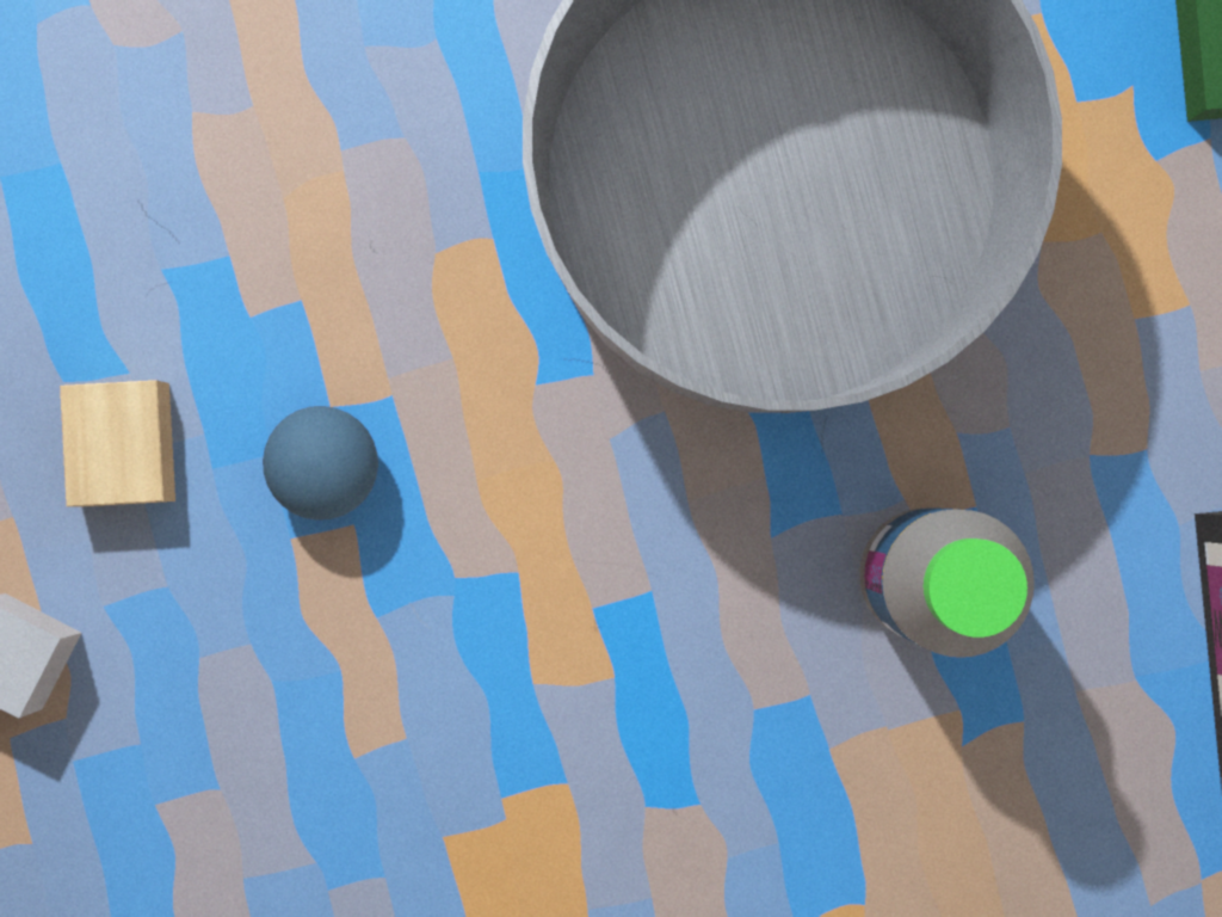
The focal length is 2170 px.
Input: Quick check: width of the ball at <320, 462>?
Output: Close to 39 mm.
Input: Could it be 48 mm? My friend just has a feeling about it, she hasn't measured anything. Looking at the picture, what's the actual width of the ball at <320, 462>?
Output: That'd be about 39 mm.
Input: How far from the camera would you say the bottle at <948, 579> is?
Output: Approximately 665 mm.
